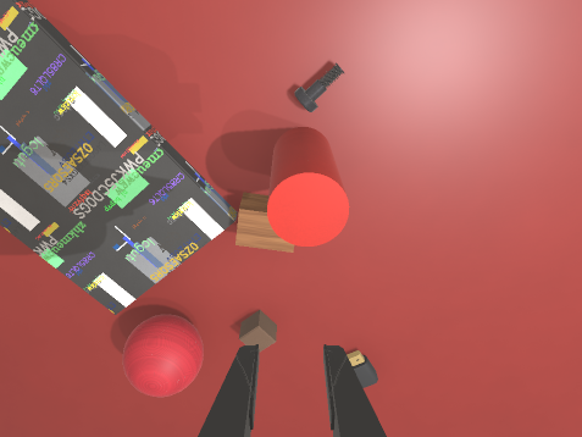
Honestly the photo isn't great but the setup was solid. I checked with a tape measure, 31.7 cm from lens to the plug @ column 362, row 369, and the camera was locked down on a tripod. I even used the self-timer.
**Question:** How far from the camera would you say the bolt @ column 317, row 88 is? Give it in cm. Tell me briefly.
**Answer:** 22.1 cm from the camera.

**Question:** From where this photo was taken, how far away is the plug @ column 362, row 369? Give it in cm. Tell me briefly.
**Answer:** Depth: 31.7 cm.

